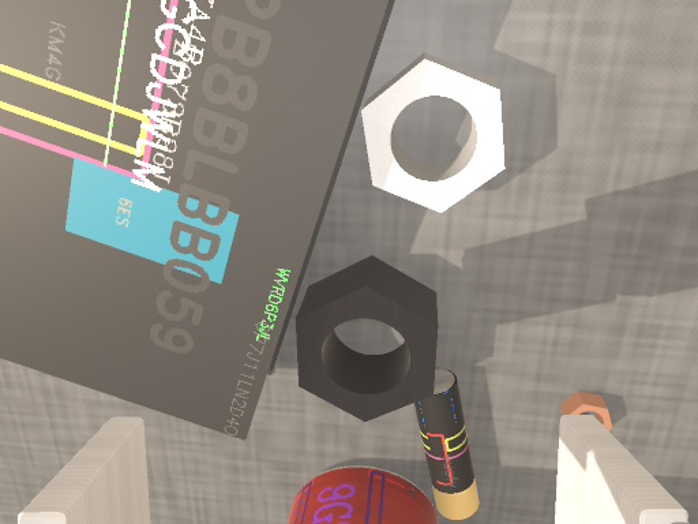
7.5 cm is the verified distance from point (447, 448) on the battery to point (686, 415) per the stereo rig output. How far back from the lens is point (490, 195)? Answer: ~16.3 cm
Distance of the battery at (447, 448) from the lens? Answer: ~18.3 cm
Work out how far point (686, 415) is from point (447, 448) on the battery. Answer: 7.5 cm
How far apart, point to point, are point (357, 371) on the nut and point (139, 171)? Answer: ~8.5 cm
